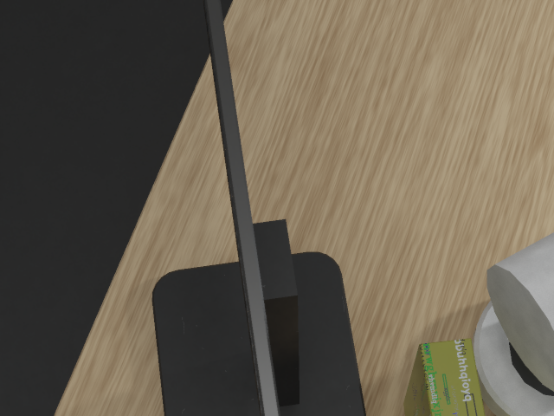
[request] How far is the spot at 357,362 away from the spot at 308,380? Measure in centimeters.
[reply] 4.5
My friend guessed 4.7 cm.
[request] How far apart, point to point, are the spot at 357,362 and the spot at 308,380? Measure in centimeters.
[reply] 4.5
